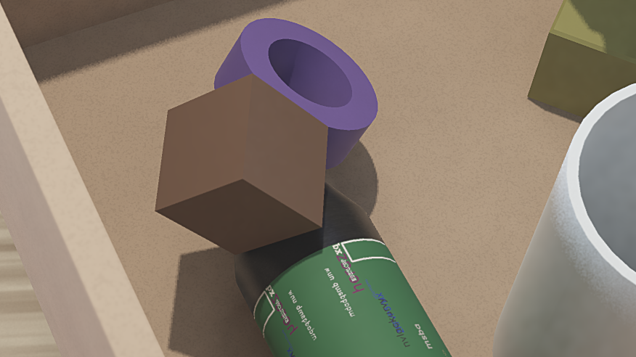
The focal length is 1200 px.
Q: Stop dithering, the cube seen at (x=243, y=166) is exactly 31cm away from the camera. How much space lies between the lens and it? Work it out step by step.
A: Depth ≈ 31.0 cm (from the question)
Answer: 31.0 cm
